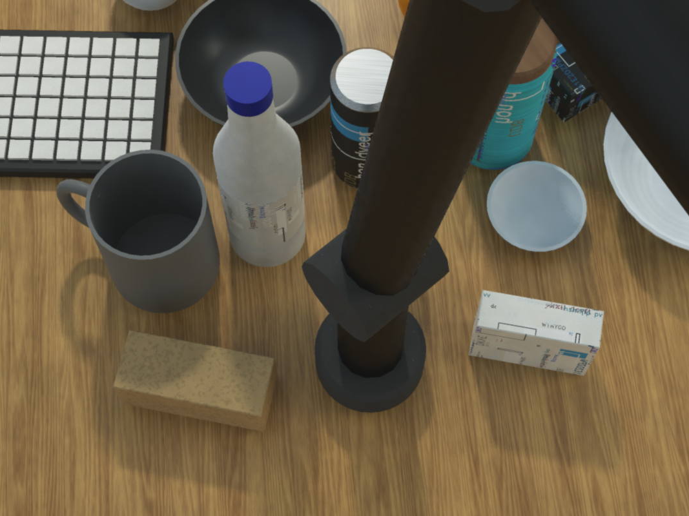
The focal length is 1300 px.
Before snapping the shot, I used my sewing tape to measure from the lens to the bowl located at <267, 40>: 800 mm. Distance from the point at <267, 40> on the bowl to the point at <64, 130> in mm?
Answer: I get 136 mm.
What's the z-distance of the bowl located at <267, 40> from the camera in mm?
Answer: 800 mm from the camera.
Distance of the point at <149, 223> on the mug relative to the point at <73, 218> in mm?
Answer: It comes to 45 mm.
